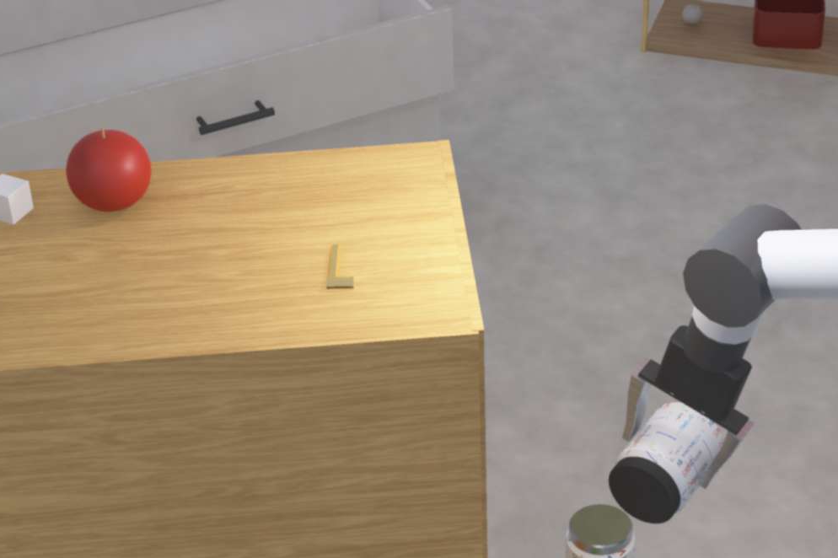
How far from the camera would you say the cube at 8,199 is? About 1.64 meters
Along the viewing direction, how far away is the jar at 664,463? About 1.79 meters
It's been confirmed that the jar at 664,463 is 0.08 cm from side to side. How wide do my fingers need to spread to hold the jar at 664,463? Roughly 0.08 meters. The 0.08 cm figure must have the wrong number or unit.
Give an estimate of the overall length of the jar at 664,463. About 0.12 meters
